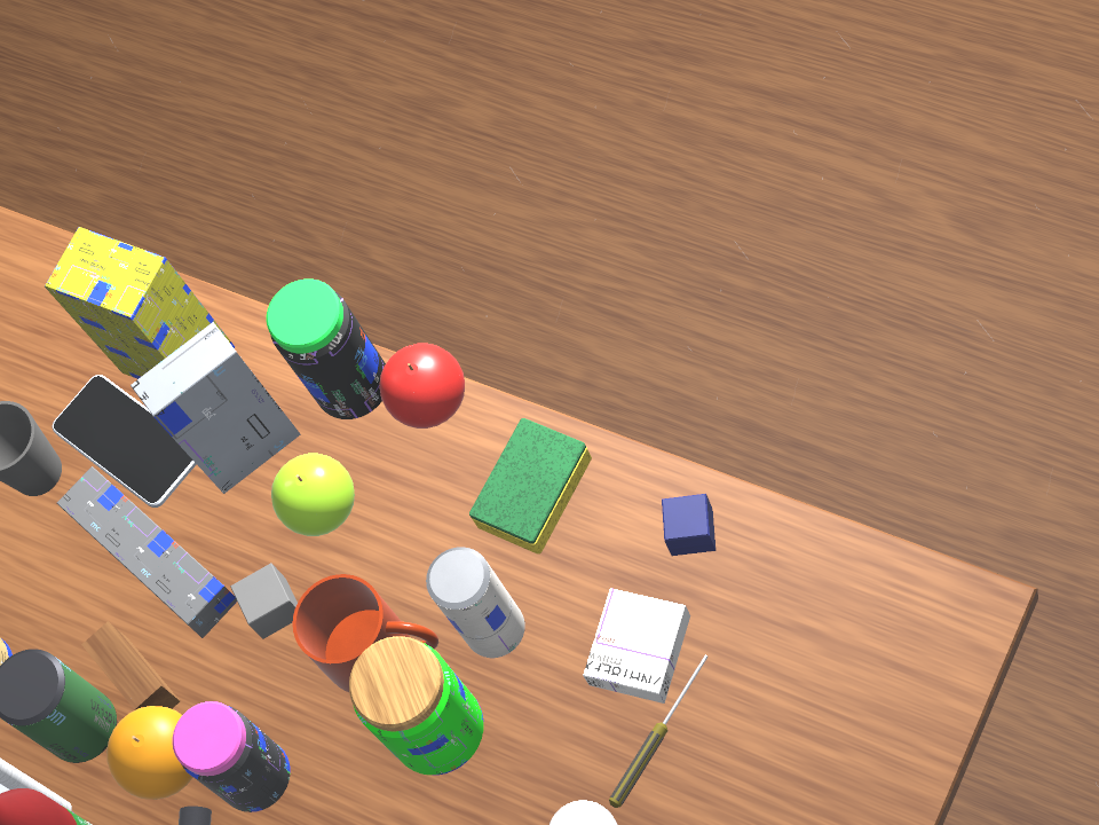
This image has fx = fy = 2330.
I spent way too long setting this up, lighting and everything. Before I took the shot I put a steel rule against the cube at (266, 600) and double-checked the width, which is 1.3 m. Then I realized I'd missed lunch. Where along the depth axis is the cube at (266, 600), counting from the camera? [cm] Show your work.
1.3 m can't be right, so I'll go by the picture.
Actual span ≈ 4.5 cm
Edge pixels: (244, 613), (290, 588)
Span in the image = √((290 - 244)² + (613 - 588)²) = 52 px
Depth = focal length × actual span / span in the image = 2330 × 4.5 / 52 = 201.6 cm
